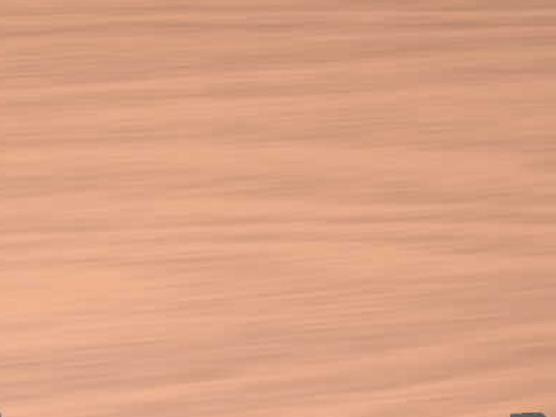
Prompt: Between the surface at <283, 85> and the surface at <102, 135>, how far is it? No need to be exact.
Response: I'd say 8cm.

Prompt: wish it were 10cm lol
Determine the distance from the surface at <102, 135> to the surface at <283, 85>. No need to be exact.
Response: Roughly 8cm in a straight line.

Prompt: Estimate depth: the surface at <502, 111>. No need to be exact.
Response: Estimated at 28cm.

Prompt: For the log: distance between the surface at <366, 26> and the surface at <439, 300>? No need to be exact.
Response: They're about 12cm apart.

